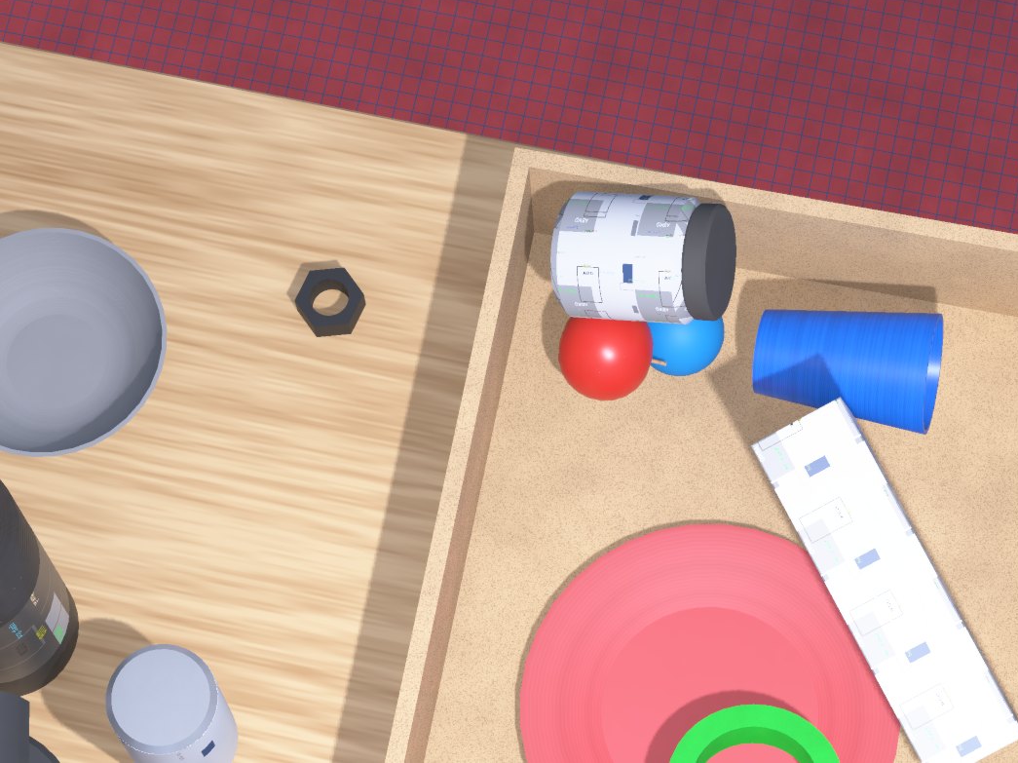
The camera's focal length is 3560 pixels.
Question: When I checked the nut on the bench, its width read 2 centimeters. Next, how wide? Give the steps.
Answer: Real span = 2.0 cm (as stated)
Answer: 2.0 cm
